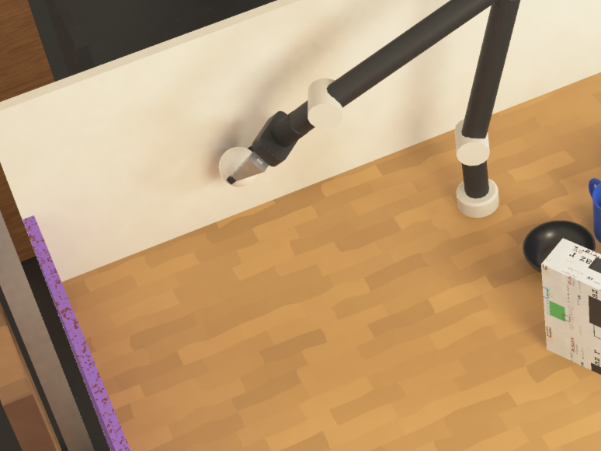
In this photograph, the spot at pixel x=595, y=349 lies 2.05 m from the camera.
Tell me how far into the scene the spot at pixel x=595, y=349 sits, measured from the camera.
2.05 m
